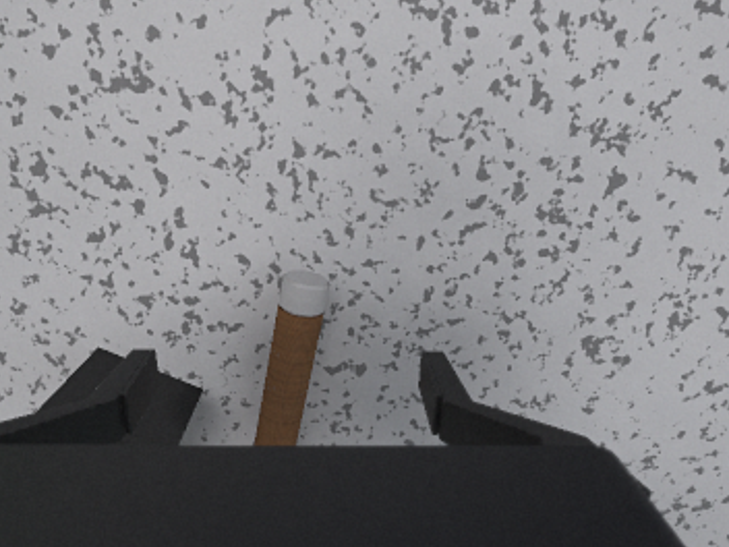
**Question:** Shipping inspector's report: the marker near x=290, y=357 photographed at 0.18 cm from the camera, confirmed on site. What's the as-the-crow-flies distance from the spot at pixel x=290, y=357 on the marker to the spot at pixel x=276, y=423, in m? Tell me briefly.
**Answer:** Close to 0.028 meters.

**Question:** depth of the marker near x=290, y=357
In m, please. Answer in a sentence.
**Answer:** 0.18 cm can't be right. It looks like about 0.182 meters.

